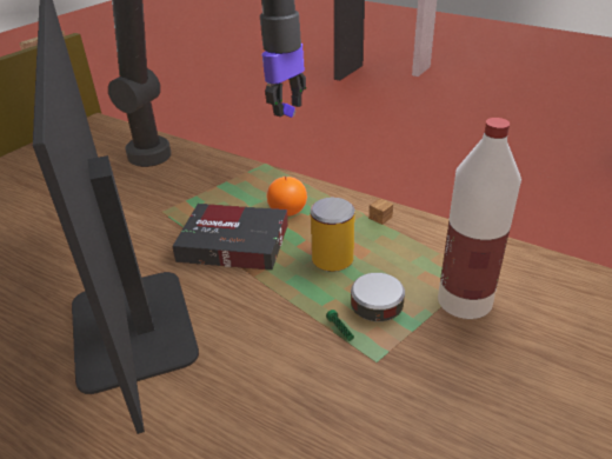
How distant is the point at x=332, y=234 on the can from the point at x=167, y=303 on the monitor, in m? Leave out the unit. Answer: 0.286
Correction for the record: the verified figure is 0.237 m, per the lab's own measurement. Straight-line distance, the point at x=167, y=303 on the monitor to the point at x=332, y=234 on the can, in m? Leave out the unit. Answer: 0.237
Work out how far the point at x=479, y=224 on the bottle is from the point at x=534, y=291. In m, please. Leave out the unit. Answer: 0.193
